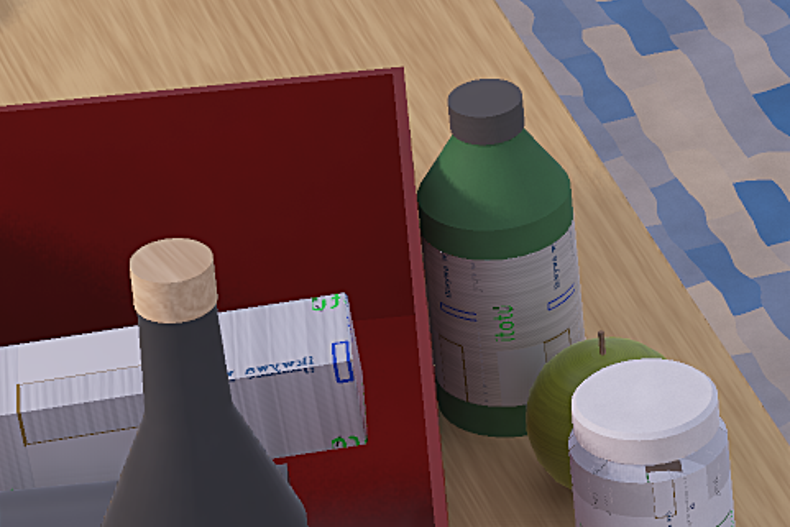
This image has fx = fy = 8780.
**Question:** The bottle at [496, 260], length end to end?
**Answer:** 15cm.

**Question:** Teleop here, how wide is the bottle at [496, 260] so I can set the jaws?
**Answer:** 6cm.

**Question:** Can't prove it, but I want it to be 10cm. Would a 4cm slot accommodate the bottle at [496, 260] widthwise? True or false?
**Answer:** False.

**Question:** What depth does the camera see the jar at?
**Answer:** 336cm.

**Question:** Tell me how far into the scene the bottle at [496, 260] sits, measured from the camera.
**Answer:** 352cm.

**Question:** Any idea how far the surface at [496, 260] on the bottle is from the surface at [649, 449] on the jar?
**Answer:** 17cm.

